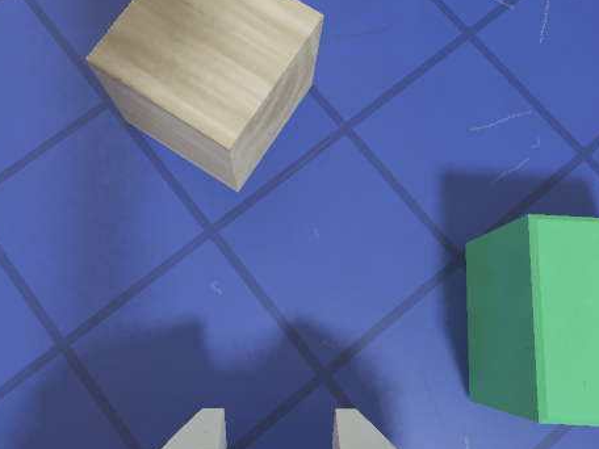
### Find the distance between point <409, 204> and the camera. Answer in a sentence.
Point <409, 204> sits 17.5 cm from the camera.

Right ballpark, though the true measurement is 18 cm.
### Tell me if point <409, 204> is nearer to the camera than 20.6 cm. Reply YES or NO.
YES

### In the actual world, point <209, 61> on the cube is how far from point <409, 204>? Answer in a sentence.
Between point <209, 61> on the cube and point <409, 204>, the distance is 7.8 cm.

